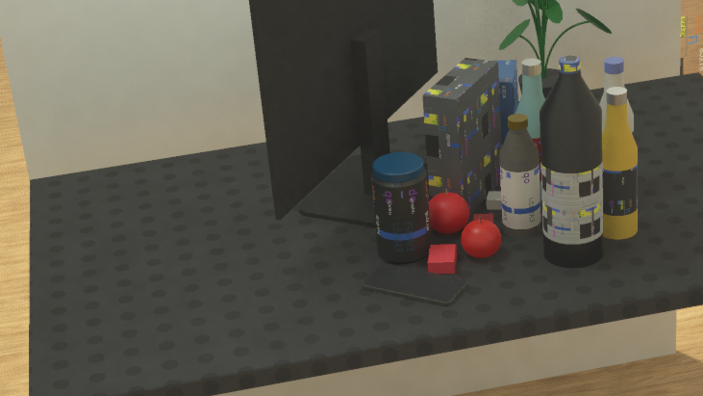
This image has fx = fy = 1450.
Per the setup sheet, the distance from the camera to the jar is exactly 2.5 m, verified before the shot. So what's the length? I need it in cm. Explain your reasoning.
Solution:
Distance ≈ 250.0 cm, as given
Edge pixels: (397, 152), (405, 263)
Size in the image = √((405 − 397)² + (263 − 152)²) = 111 px
Real size = distance × size in the image / focal length = 250.0 × 111 / 1450 = 19.1 cm
